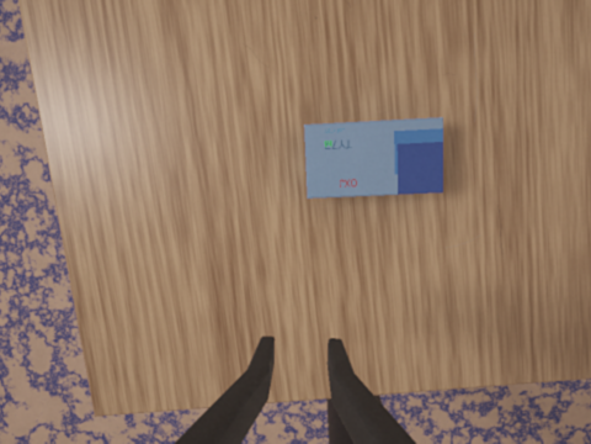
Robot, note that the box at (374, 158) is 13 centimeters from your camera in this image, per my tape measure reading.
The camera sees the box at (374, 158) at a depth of 13 centimeters.
